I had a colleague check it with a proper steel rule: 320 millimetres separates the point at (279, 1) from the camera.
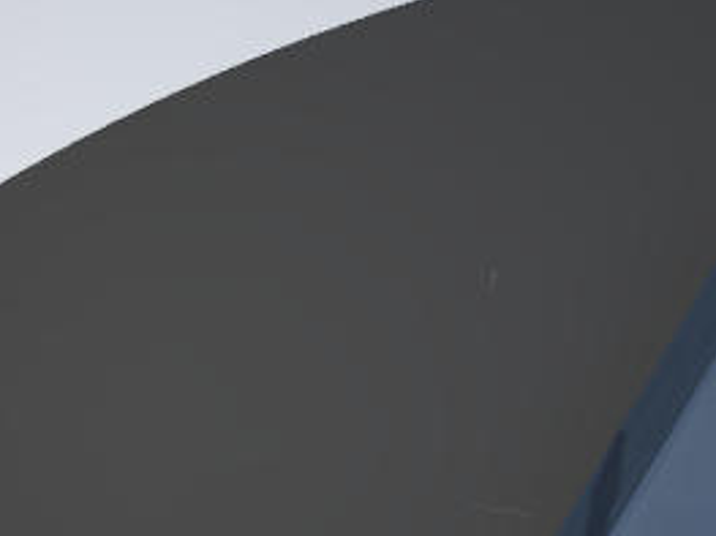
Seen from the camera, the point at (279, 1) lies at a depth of 320 millimetres.
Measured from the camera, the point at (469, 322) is 296 millimetres away.
